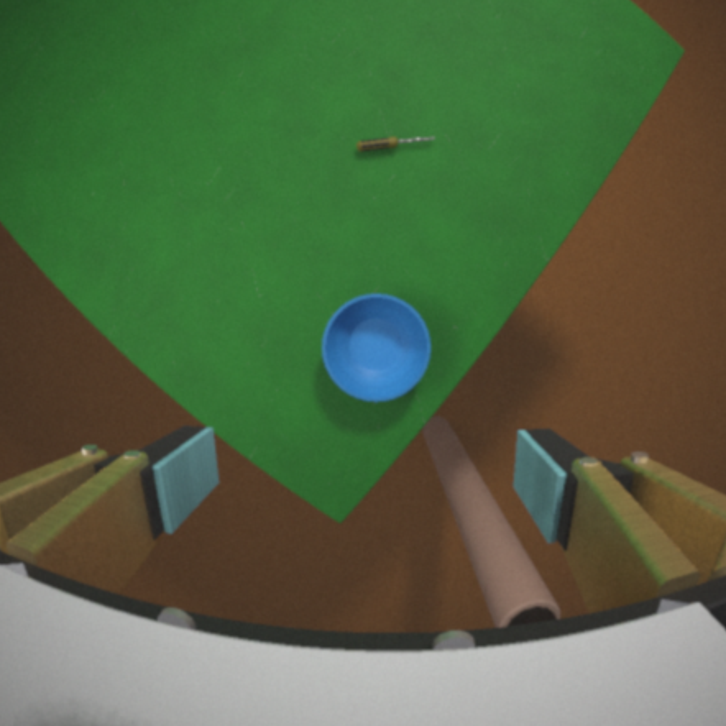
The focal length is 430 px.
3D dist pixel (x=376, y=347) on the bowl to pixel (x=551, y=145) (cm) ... 30.3
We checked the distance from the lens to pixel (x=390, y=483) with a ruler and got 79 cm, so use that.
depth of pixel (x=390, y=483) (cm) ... 79
